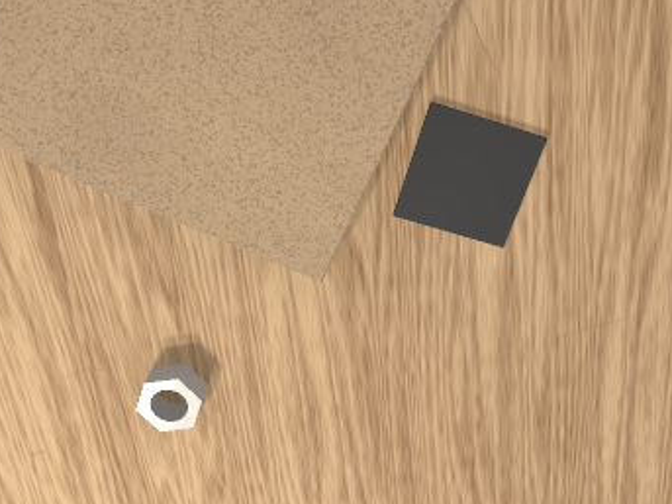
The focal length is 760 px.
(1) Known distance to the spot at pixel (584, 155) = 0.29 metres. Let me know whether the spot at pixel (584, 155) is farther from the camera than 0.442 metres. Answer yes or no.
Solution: No
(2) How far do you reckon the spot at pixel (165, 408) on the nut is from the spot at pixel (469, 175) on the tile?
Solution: The direct distance between the spot at pixel (165, 408) on the nut and the spot at pixel (469, 175) on the tile works out to 0.167 metres.
